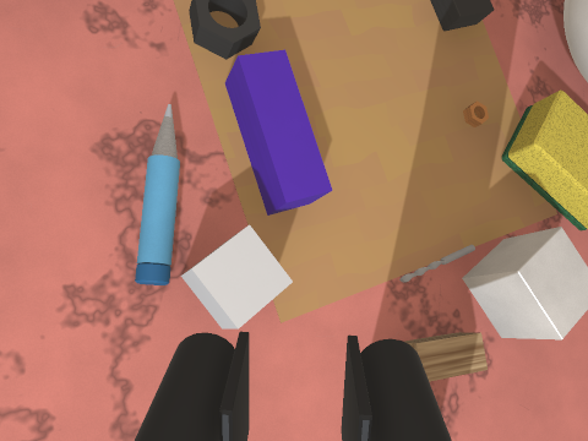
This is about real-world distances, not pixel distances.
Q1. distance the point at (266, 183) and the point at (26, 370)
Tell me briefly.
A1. About 6.2 inches.

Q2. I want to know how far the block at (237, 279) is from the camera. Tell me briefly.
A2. Approximately 9.7 inches.

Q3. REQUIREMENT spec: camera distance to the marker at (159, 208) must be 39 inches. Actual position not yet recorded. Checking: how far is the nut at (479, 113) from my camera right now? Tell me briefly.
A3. 14.8 inches.

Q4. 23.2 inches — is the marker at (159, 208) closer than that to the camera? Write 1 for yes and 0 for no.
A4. 1

